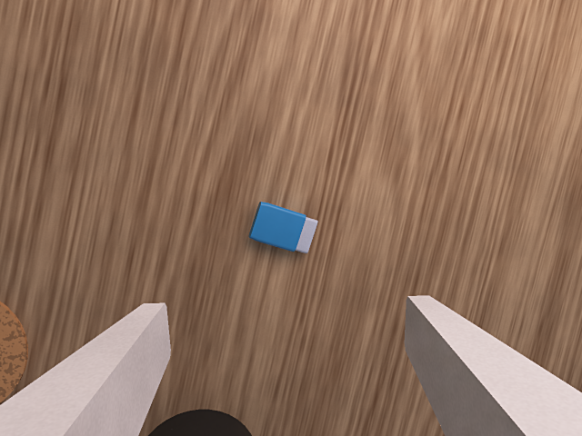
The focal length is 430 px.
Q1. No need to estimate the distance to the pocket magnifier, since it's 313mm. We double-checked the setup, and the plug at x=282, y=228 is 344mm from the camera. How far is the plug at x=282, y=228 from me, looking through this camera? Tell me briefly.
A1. The camera is 344mm from the plug at x=282, y=228.

